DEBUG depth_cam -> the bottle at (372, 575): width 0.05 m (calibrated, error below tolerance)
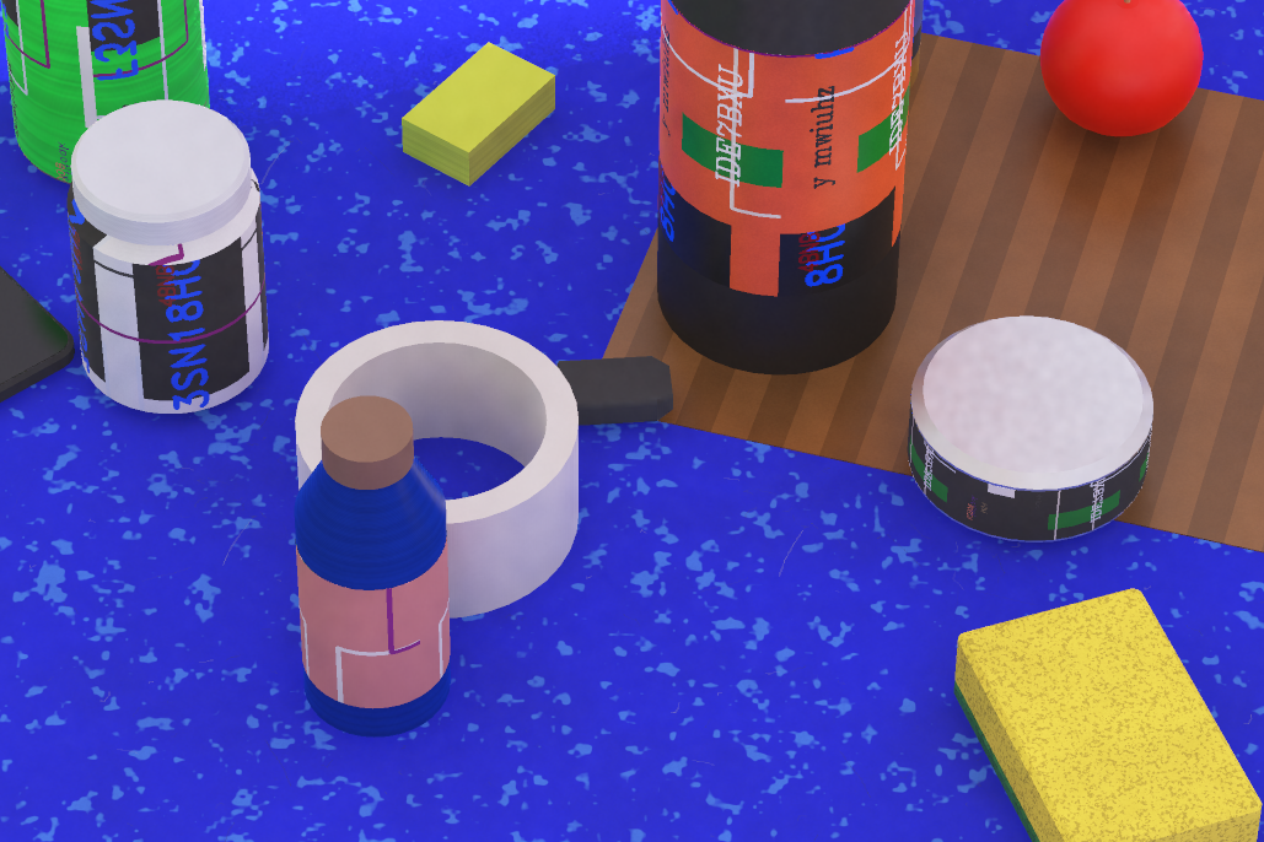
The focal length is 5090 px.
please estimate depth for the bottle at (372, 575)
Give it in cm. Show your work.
Actual size ≈ 5.0 cm, as given
Edge pixels: (298, 569), (447, 562)
Size in the image = √((447 − 298)² + (569 − 562)²) = 149 px
Depth = focal length × actual size / size in the image = 5090 × 5.0 / 149 = 170.8 cm
